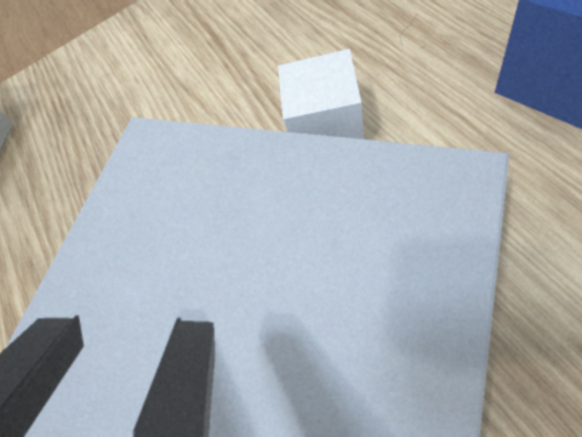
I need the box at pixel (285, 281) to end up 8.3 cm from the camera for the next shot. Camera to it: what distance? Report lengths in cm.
roughly 11.8 cm
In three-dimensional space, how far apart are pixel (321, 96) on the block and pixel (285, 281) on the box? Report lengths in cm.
roughly 6.2 cm
